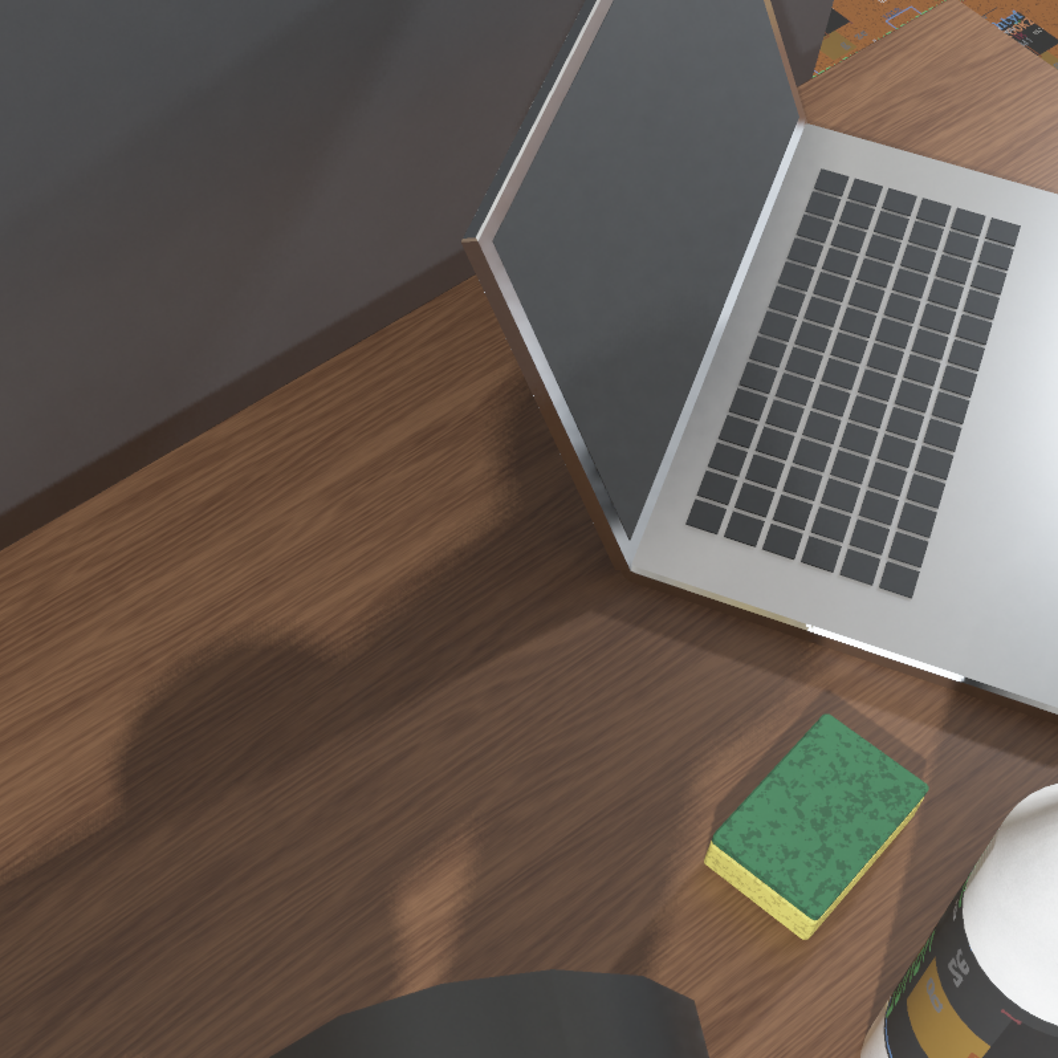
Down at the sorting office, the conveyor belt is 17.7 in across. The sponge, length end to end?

3.5 in

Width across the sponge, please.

2.2 in

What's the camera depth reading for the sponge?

32.8 in

